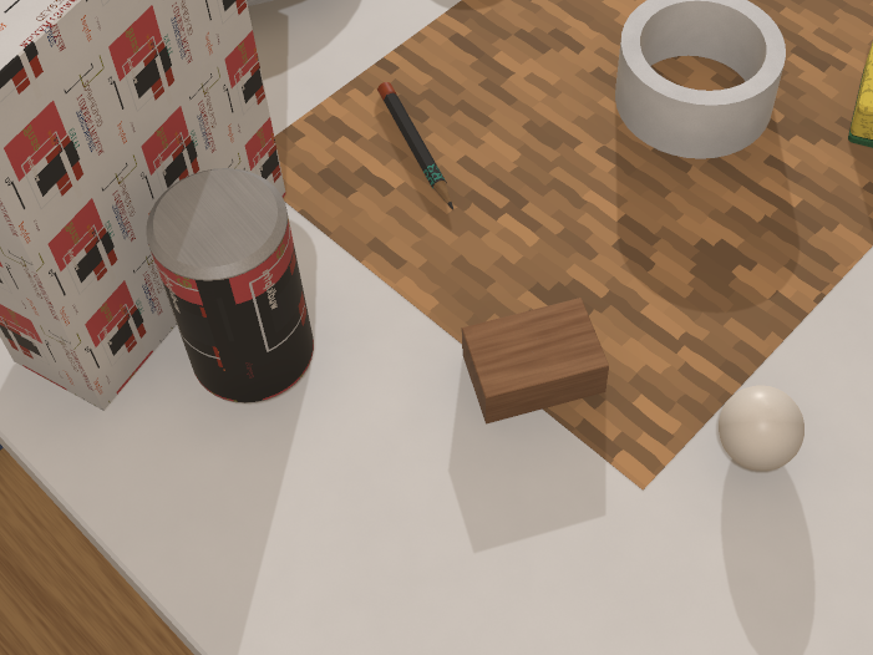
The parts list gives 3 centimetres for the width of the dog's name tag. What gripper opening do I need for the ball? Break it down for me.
Distance from the camera: about 64.6 cm
Edge pixels: (731, 398), (791, 458)
Size in the image = sqrt((791 - 731)^2 + (458 - 398)^2) = 85 px
Focal length: about 1300 px
True size = distance from the camera * size in the image / focal length = 64.6 * 85 / 1300 = 4.2 cm
